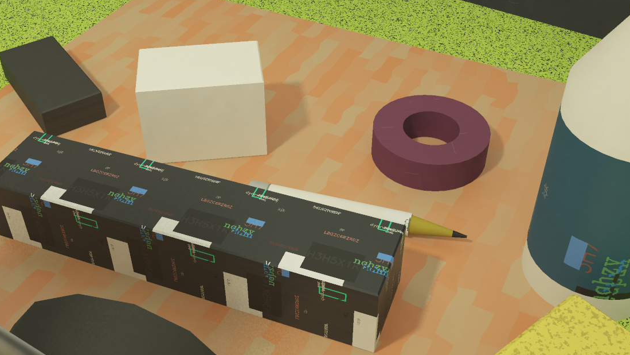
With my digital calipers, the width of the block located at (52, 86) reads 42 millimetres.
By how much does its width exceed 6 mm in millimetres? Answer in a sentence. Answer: It works out to 36 mm.
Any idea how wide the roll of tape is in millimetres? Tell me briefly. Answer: 63 mm
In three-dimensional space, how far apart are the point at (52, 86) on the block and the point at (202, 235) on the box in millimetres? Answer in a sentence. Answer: It comes to 188 mm.
